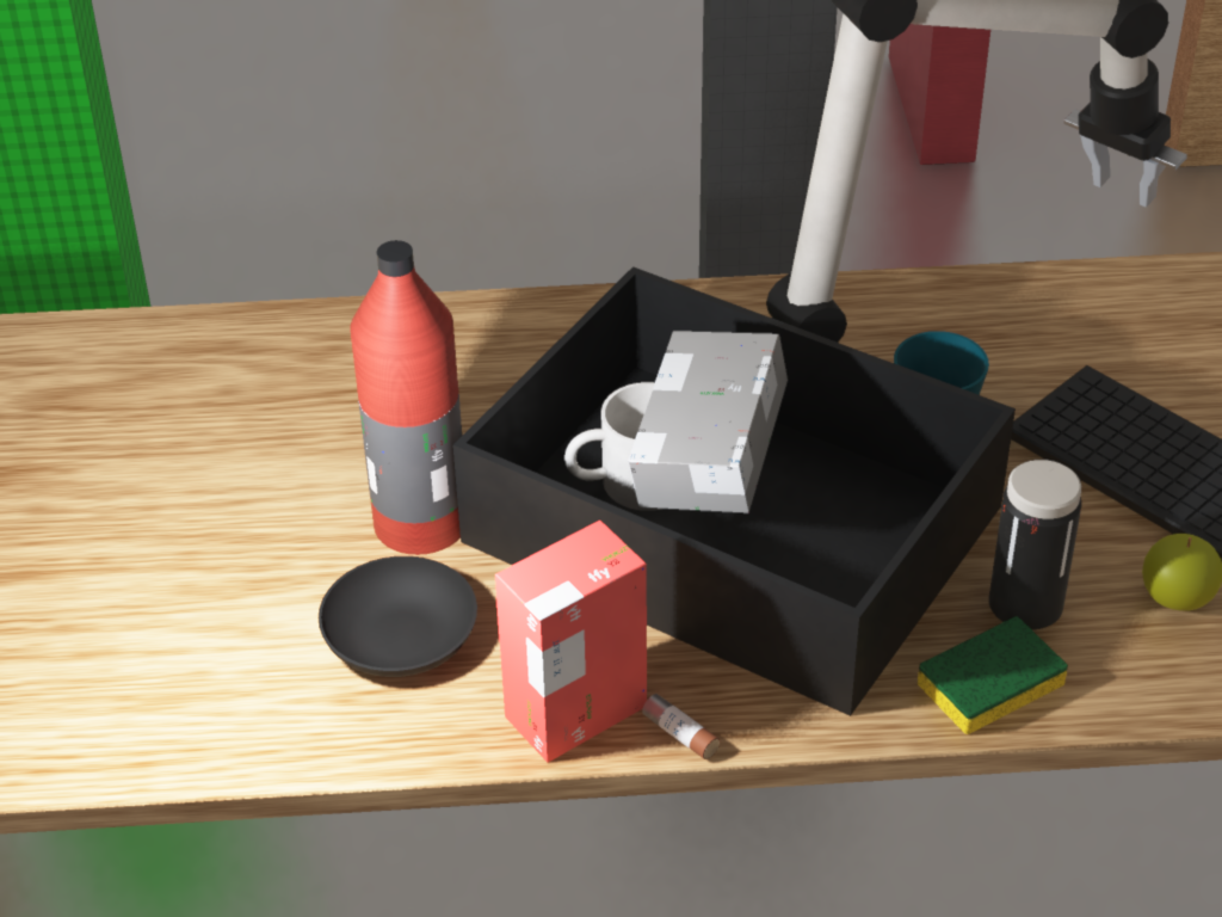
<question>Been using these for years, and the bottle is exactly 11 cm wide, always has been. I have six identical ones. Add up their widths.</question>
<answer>66 cm</answer>
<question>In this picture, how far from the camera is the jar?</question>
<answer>approximately 238 cm</answer>
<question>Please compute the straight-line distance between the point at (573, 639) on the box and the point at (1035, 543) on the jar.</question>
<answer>approximately 52 cm</answer>
